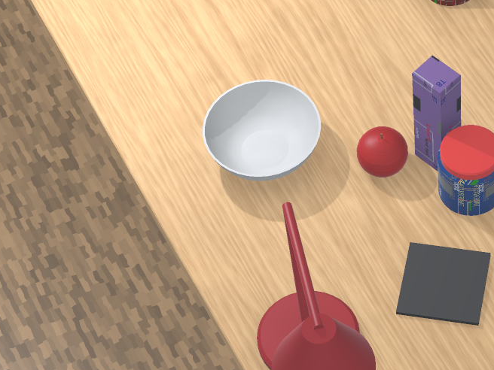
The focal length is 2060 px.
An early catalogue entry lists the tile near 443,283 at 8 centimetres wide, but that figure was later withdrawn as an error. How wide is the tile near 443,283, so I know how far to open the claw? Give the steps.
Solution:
Depth: about 269.6 cm
Endpoints: (403, 277), (484, 289)
Size in the image = sqrt((484 - 403)^2 + (289 - 277)^2) = 82 px
Physical size = depth * size in the image / focal length = 269.6 * 82 / 2060 = 10.7 cm
